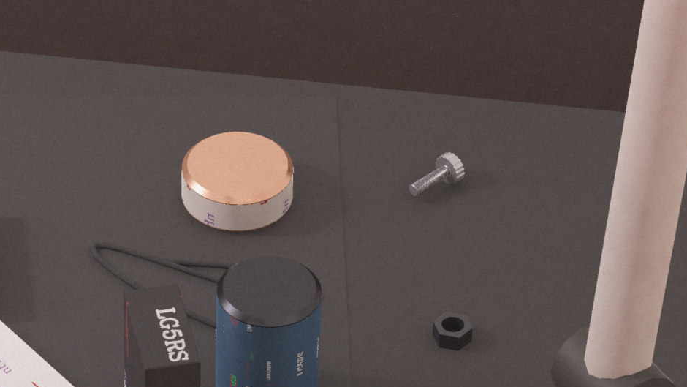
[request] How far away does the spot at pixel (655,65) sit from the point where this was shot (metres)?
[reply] 2.36 m
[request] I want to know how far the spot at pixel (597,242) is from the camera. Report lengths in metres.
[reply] 2.85 m
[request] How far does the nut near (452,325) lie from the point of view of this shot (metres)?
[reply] 2.76 m
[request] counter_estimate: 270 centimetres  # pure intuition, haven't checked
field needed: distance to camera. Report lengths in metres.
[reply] 2.76 m
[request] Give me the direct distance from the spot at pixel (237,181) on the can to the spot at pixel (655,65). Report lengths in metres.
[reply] 0.55 m
